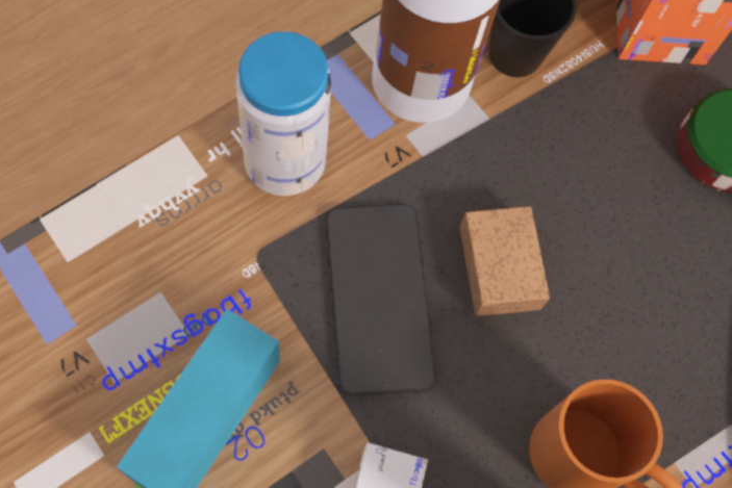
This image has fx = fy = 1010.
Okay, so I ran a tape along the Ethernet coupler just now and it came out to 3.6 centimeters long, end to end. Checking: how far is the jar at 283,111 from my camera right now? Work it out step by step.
True size ≈ 6.5 cm
Edges: (240, 113), (328, 113)
Apparent size = 328 − 240 = 88 px
Distance from the camera = focal length × true size ÷ apparent size = 1010 × 6.5 ÷ 88 = 74.6 cm
